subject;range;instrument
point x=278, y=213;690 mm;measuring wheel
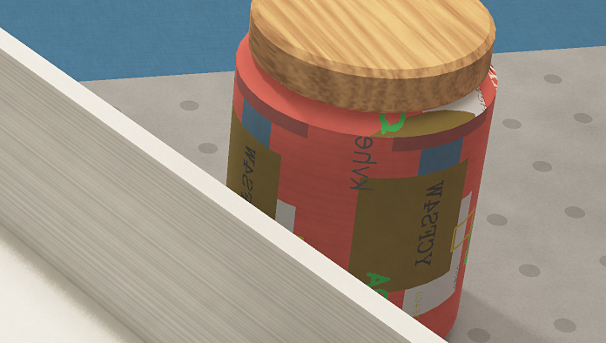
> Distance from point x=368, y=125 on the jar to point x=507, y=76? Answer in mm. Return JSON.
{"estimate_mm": 313}
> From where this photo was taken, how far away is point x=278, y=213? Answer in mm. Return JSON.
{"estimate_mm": 690}
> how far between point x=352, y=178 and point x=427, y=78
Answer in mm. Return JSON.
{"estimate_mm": 50}
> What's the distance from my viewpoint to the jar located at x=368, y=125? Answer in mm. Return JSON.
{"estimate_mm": 658}
